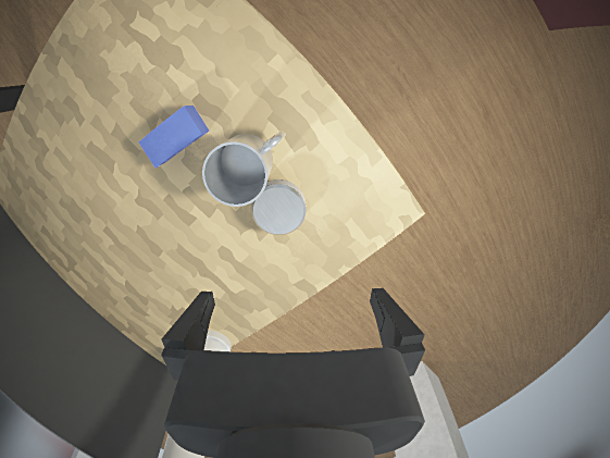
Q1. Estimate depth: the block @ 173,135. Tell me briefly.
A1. Somewhere near 364mm.

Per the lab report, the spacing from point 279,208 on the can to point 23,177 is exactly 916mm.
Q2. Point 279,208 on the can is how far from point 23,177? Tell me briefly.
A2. I get 916mm.

